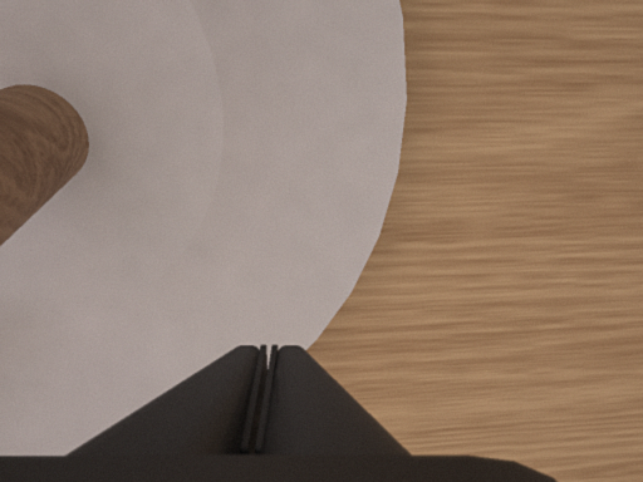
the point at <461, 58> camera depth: 16 cm
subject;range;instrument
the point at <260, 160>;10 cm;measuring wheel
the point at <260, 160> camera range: 10 cm
